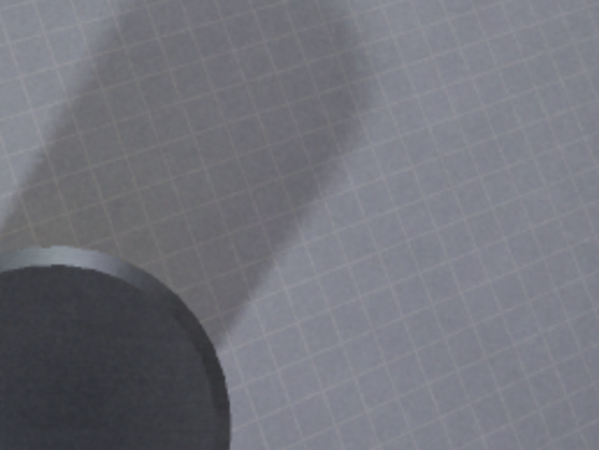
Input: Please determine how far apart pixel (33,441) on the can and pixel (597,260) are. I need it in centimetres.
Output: 23.3 cm.
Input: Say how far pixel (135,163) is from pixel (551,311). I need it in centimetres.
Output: 16.1 cm.
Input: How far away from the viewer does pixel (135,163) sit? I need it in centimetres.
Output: 29 cm.
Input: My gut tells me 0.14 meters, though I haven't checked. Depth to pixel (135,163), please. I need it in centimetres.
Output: 29 cm.
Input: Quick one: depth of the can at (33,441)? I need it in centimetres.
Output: 17 cm.
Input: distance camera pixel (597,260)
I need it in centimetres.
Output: 33.4 cm.
